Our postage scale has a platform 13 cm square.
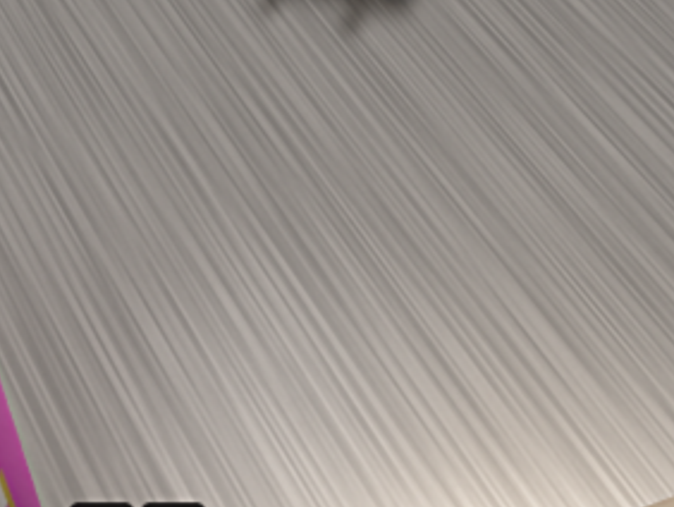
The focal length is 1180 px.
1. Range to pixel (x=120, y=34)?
24.3 cm
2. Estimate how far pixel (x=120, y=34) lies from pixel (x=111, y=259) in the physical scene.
5.7 cm
